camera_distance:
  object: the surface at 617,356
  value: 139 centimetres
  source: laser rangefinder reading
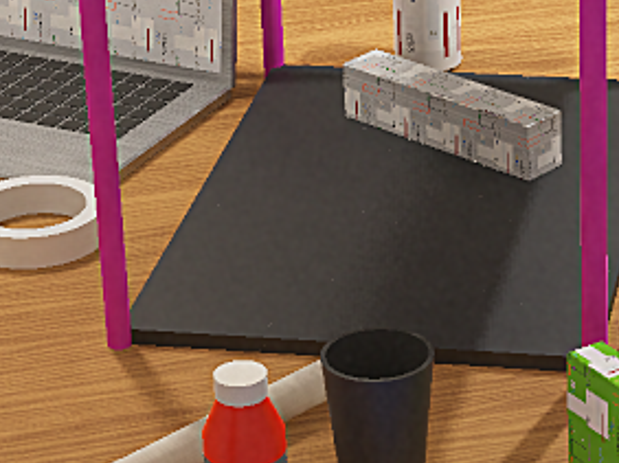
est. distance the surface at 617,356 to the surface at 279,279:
28 centimetres.
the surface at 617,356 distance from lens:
139 centimetres.
